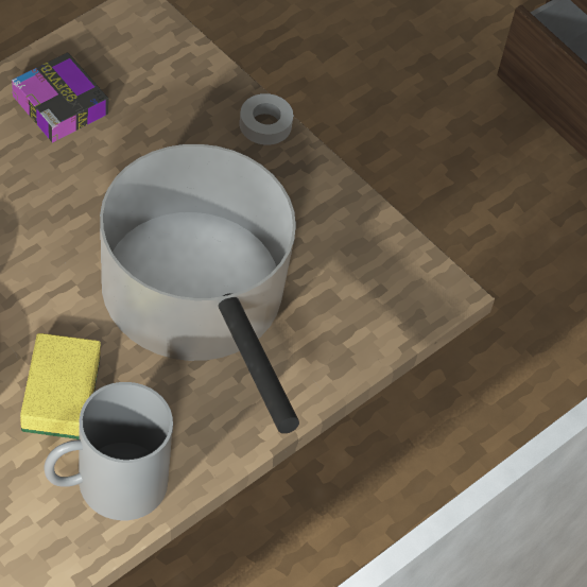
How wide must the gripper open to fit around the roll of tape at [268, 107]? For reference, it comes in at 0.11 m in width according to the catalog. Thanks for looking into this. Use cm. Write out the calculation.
Physical span ≈ 11.0 cm (as stated)
So the width is 11.0 cm.
